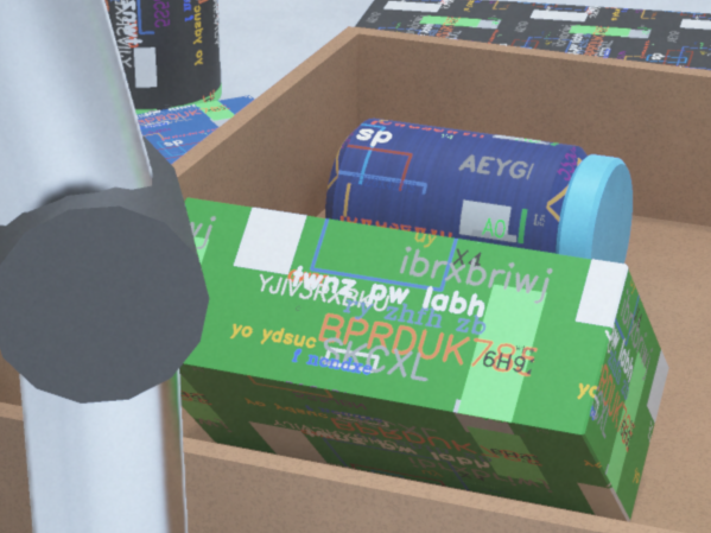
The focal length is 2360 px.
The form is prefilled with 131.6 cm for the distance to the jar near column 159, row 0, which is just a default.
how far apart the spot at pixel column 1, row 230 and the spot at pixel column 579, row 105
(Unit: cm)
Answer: 51 cm.
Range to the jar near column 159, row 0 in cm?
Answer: 117.5 cm.
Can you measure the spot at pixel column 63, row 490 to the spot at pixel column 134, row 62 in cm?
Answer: 57.5 cm.
